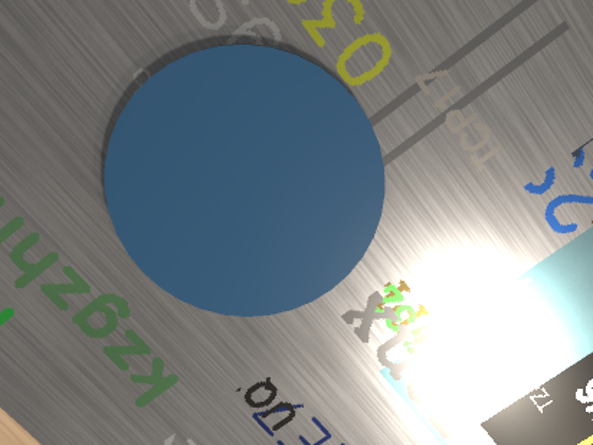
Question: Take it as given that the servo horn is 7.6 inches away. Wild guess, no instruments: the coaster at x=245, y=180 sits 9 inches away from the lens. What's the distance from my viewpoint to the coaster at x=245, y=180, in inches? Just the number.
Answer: 9.9

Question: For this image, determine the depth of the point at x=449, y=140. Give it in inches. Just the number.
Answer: 10

